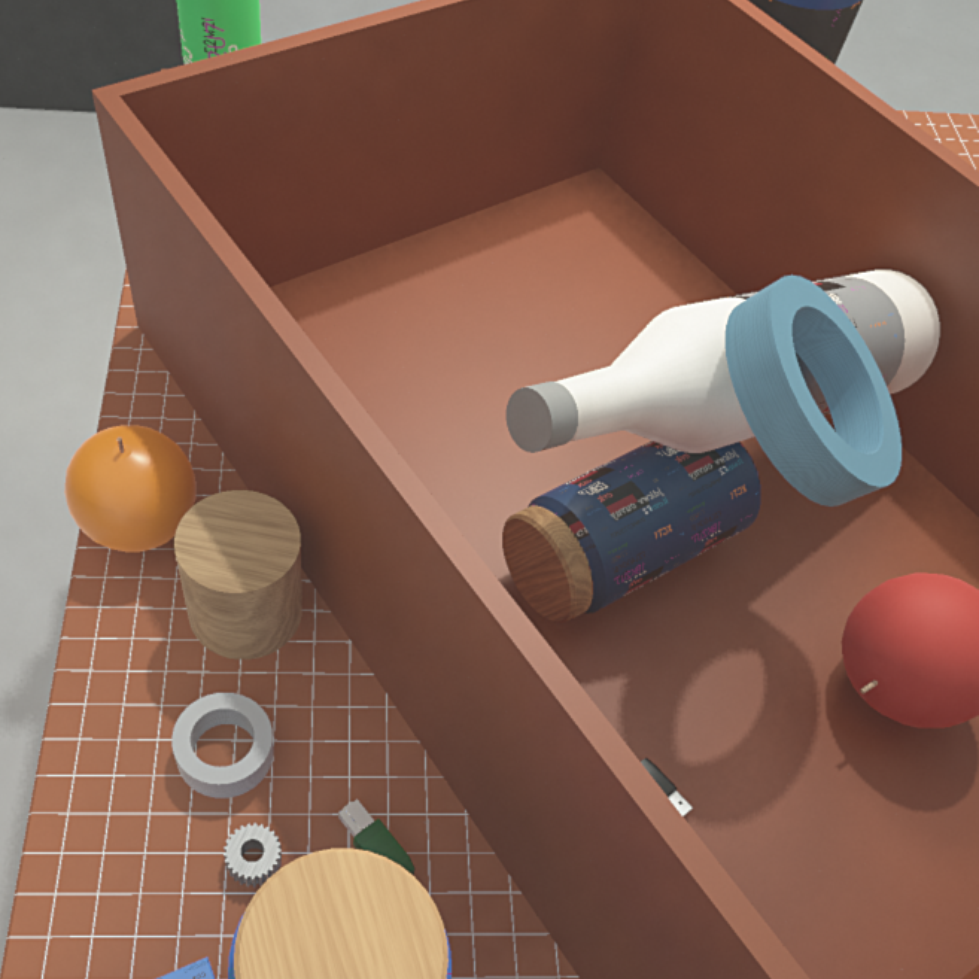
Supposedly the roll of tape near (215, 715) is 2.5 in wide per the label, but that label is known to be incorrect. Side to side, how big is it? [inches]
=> 1.9 in
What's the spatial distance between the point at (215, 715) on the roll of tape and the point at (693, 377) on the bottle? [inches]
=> 11.5 in
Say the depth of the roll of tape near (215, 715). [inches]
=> 21.2 in
